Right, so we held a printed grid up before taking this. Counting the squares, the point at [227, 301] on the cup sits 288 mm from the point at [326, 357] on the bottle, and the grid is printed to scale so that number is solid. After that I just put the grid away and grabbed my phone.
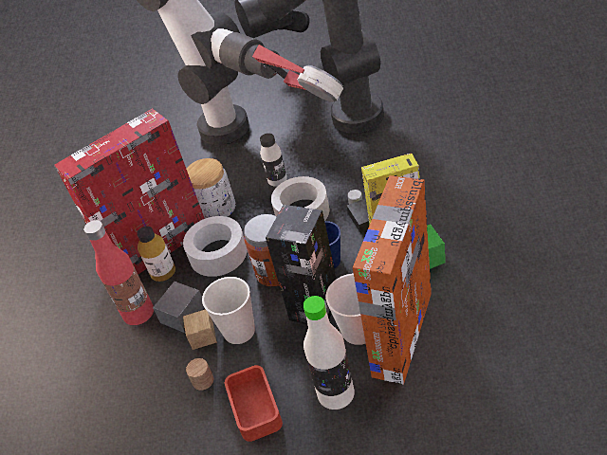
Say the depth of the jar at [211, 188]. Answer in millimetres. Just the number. 1429
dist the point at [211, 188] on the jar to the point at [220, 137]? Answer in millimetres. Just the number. 256
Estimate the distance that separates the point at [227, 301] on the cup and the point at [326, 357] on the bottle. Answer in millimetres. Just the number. 288
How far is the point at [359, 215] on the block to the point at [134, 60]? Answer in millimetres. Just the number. 942
